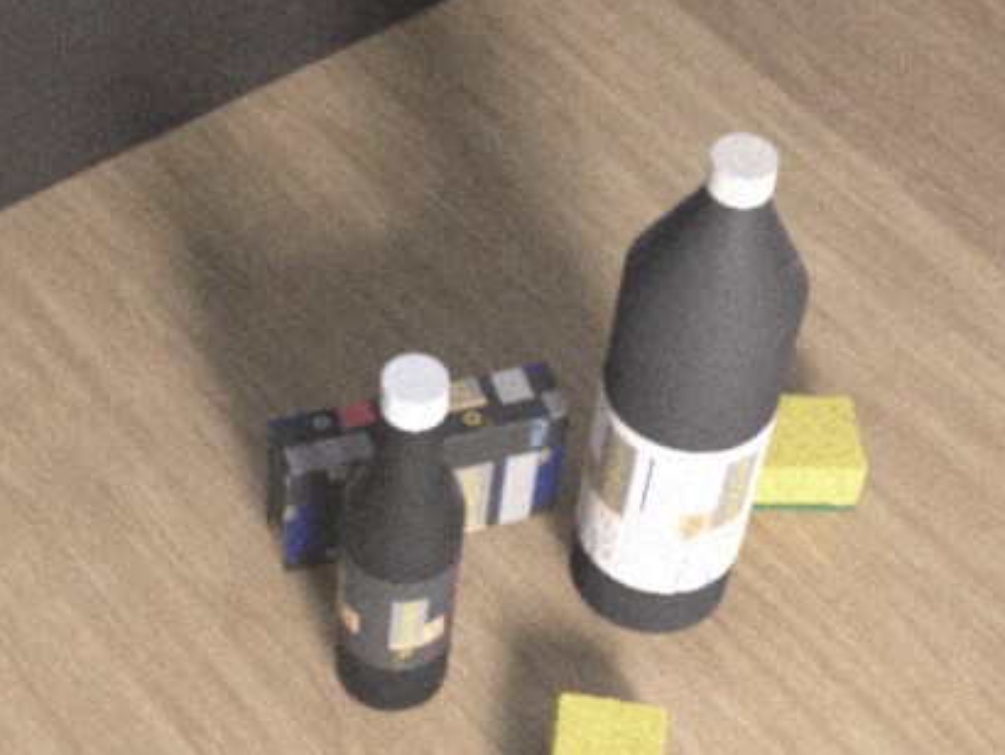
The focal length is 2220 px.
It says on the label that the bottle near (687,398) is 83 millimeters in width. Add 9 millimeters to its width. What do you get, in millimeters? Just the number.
92
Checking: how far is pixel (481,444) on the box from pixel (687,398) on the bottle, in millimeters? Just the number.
157
